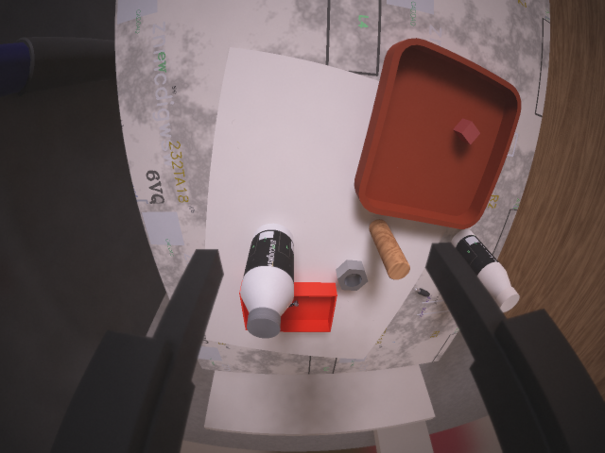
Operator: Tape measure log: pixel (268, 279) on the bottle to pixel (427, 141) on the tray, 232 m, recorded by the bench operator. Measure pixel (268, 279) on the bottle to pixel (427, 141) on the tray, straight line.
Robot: That 232 m doesn't fit this picture. I'd estimate 232mm.
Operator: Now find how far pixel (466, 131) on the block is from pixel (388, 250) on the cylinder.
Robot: They're about 163mm apart.
